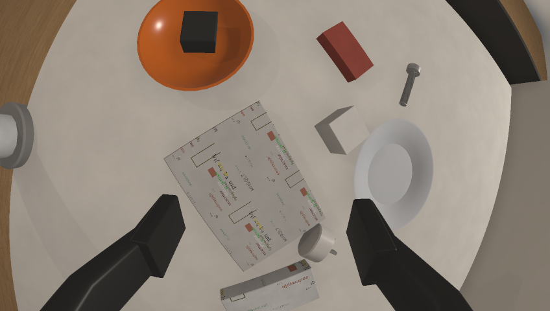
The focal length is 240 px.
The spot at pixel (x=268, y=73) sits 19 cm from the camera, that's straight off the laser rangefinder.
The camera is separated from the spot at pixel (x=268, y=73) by 19 cm.
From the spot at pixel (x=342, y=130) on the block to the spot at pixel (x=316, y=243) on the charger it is 9.3 cm.
